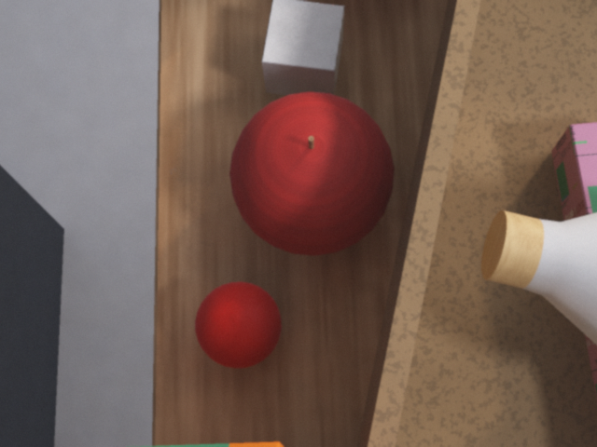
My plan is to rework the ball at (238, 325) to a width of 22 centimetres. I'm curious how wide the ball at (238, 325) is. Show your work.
Depth ≈ 42.8 cm
Opposite edges: (195, 325), (281, 325)
Apparent size = 281 - 195 = 86 px
Focal length ≈ 880 px
True size = depth × apparent size / focal length = 42.8 × 86 / 880 = 4.2 cm
